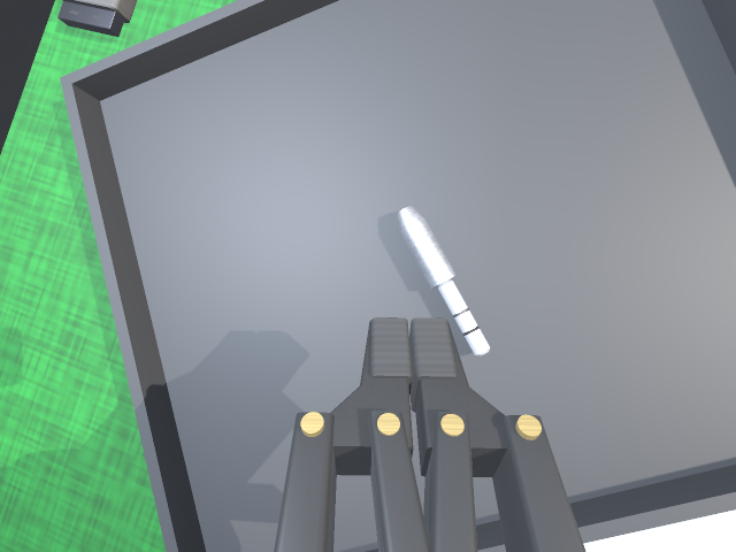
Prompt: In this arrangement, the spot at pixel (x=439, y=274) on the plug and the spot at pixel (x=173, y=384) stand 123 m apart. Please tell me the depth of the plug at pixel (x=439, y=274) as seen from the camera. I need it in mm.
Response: Around 146mm.

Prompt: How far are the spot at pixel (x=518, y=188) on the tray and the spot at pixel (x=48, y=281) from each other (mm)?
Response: I get 216mm.

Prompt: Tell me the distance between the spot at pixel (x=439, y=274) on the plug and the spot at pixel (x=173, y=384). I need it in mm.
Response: Roughly 123mm. The 123 m figure must have the wrong number or unit.

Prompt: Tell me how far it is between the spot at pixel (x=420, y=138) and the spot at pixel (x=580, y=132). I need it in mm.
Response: It's about 61mm.

